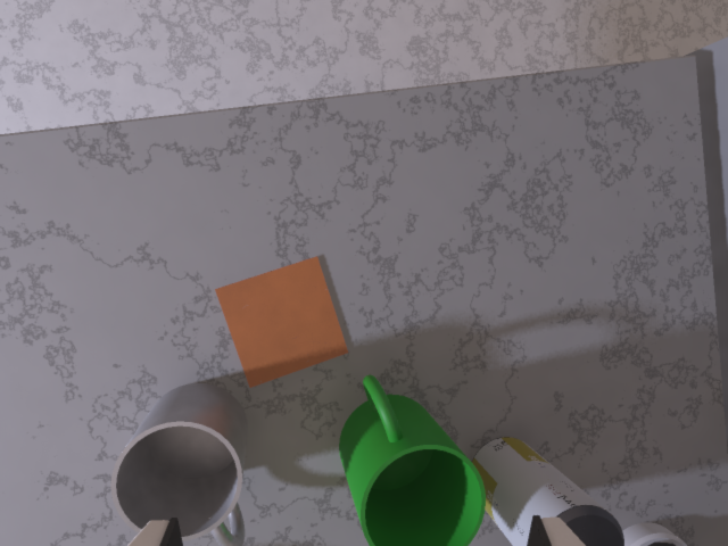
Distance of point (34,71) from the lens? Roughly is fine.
around 112 cm
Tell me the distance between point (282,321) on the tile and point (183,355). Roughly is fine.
around 8 cm
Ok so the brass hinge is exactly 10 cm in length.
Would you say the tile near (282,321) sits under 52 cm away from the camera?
yes
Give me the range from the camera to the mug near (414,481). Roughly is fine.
around 43 cm
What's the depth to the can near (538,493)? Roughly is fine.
around 35 cm
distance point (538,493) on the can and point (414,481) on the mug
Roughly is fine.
around 11 cm
